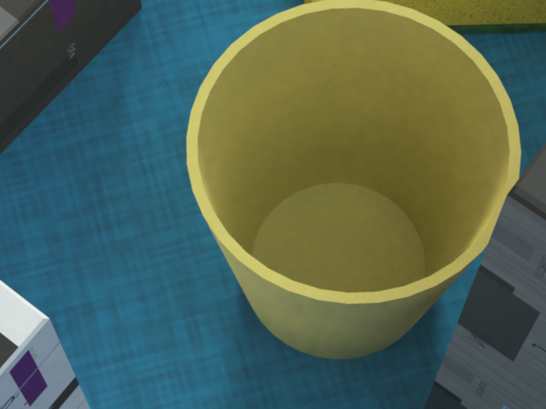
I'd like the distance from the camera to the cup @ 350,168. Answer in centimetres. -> 49.6
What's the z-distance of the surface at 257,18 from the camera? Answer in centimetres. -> 53.2
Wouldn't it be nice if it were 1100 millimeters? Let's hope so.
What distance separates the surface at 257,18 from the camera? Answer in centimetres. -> 53.2
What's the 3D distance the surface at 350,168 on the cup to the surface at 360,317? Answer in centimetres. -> 9.5
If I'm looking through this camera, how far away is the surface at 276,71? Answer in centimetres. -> 43.8
